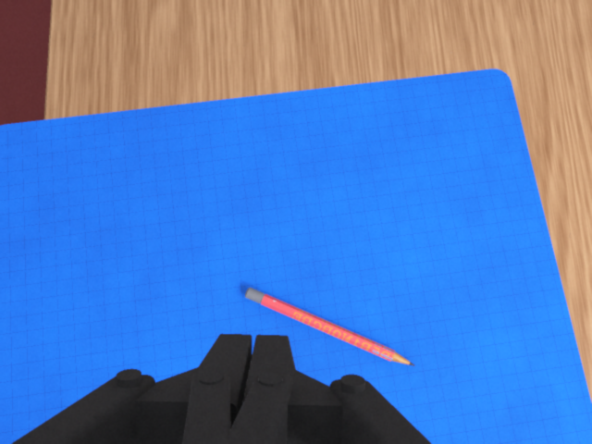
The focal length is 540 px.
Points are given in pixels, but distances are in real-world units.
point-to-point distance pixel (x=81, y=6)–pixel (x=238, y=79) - 125 millimeters
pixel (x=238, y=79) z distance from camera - 376 millimeters
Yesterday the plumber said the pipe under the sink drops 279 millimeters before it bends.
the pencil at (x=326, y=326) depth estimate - 332 millimeters
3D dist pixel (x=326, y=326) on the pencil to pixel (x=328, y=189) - 90 millimeters
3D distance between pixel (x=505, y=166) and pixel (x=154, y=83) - 246 millimeters
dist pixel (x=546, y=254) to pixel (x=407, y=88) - 145 millimeters
